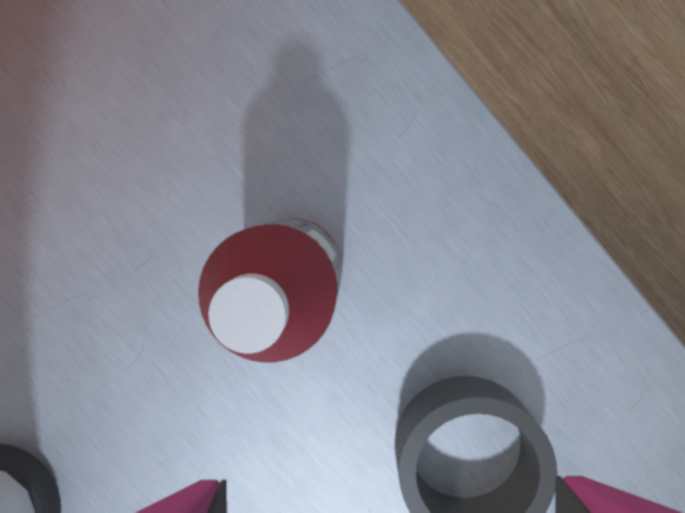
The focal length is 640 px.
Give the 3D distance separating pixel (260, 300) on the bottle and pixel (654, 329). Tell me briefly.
Approximately 30.3 cm.
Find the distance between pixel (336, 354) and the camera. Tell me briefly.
Somewhere near 43.6 cm.
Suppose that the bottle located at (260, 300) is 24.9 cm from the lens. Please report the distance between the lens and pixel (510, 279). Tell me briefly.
The depth is 42.9 cm.
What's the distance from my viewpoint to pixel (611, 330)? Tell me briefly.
The depth is 43.1 cm.
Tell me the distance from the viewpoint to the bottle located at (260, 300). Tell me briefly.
It's 24.9 cm away.
